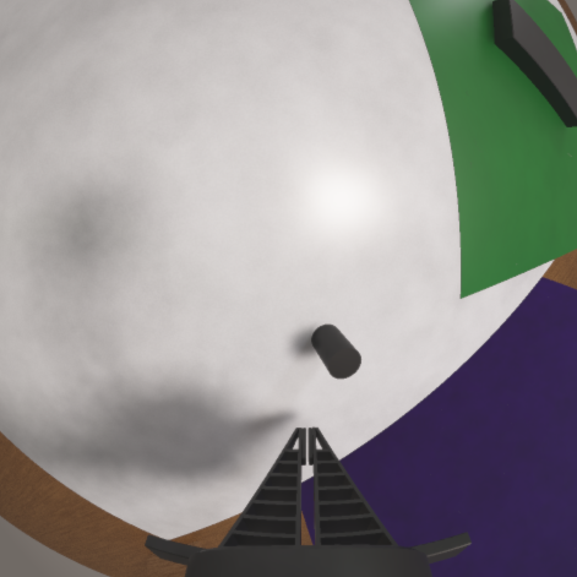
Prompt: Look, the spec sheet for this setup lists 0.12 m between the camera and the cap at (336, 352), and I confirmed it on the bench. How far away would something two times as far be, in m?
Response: 0.24

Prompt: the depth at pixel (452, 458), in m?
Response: 0.384

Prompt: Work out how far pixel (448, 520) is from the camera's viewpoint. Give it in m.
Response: 0.291

